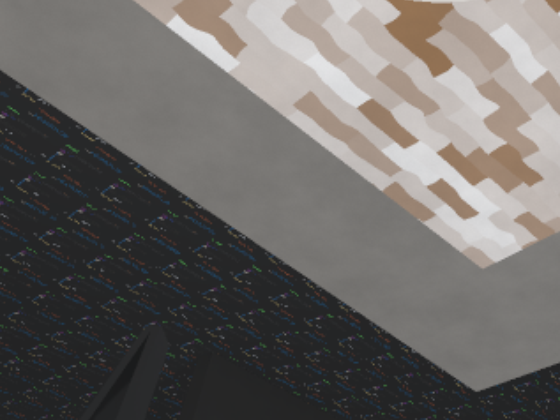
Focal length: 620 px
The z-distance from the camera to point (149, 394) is 13 cm.
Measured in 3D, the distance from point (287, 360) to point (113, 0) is 201 cm.
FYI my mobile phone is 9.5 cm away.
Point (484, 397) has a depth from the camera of 231 cm.
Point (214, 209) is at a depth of 51 cm.
